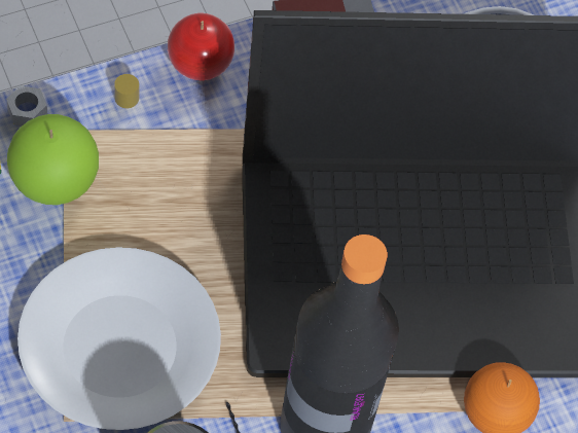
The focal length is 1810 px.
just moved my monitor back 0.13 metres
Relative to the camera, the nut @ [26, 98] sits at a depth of 1.64 metres.
